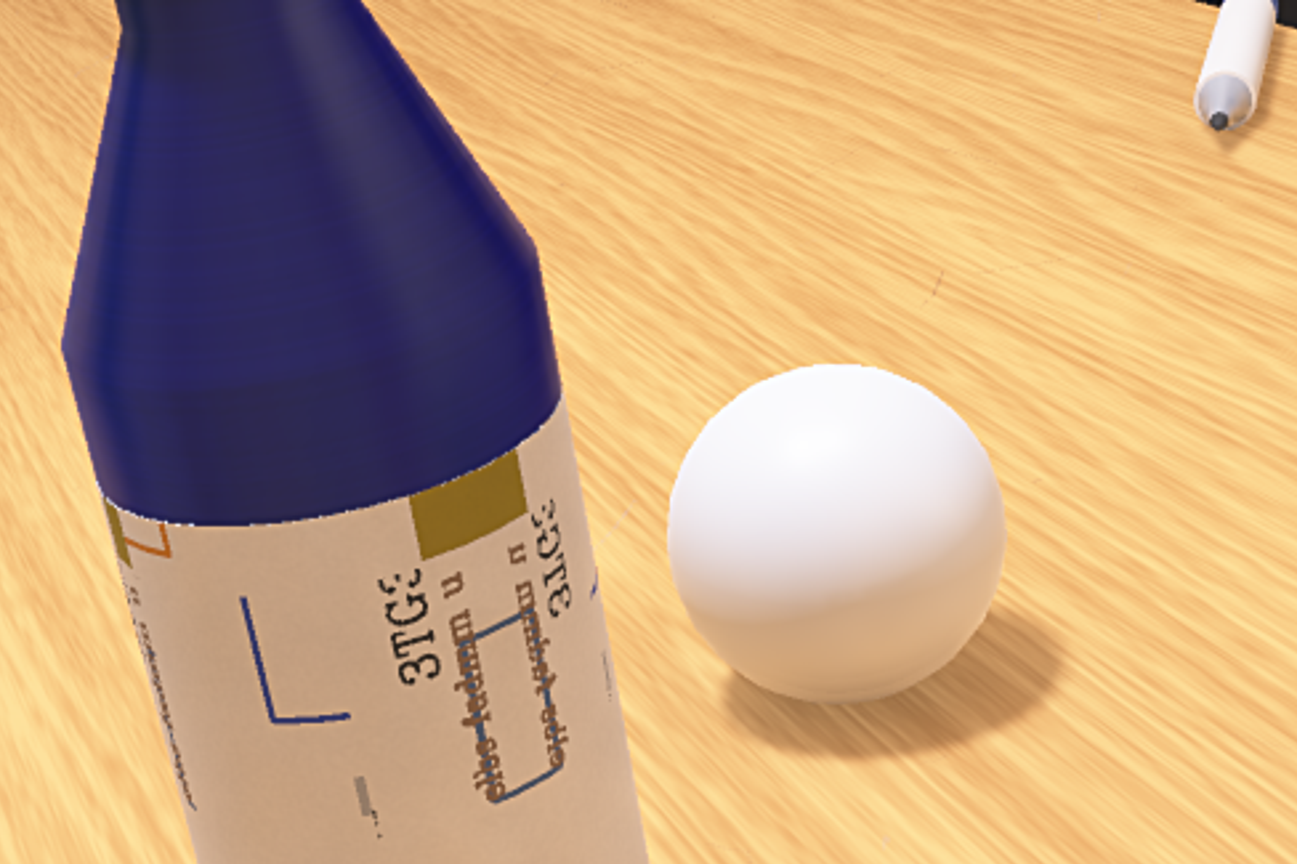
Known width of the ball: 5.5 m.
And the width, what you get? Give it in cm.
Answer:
That 5.5 m doesn't fit this picture. I'd estimate 5.5 cm.
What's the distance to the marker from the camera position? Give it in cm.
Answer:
70.7 cm
